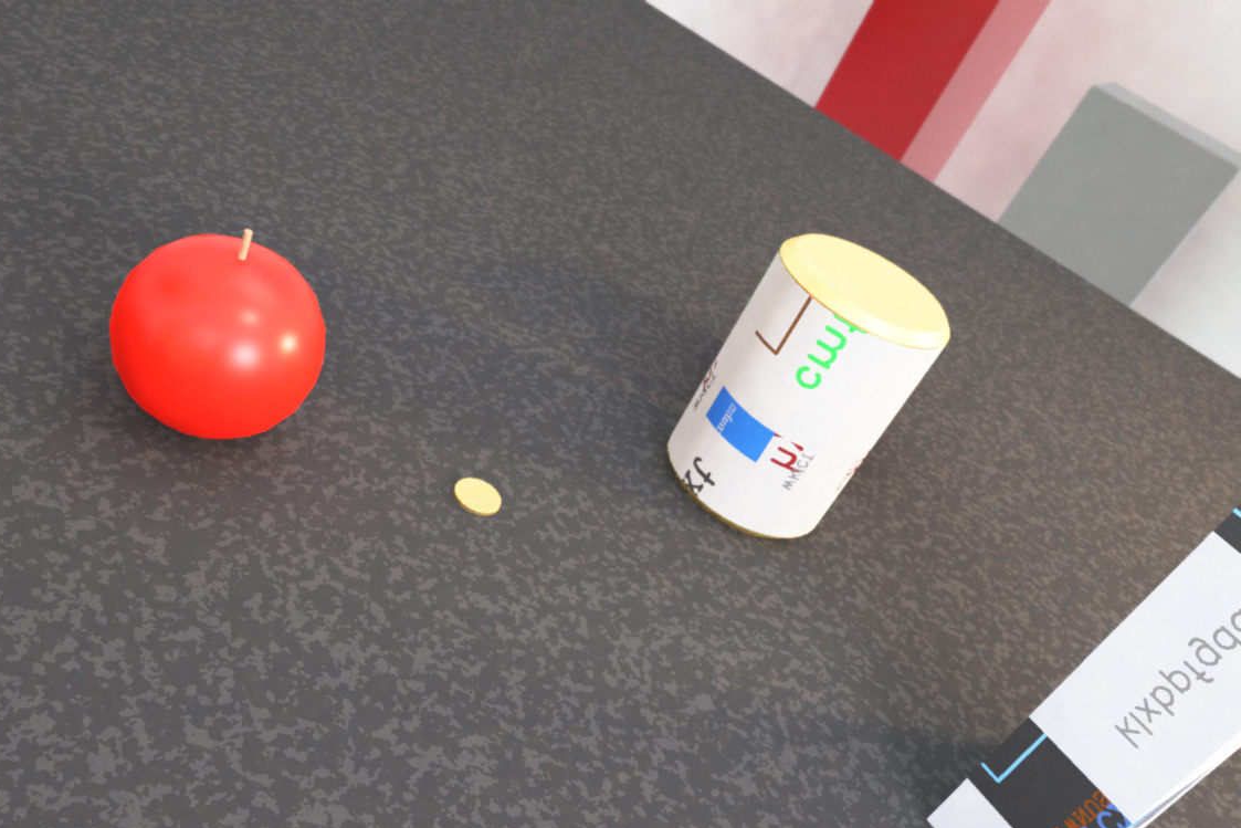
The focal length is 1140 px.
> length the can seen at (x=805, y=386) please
12.5 cm
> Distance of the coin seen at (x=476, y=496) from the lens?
42.7 cm
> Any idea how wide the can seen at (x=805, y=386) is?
7.1 cm
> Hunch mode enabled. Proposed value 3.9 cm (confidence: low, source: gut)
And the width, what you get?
7.1 cm
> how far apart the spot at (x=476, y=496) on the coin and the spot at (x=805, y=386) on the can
13.2 cm
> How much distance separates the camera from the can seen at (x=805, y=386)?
43.7 cm
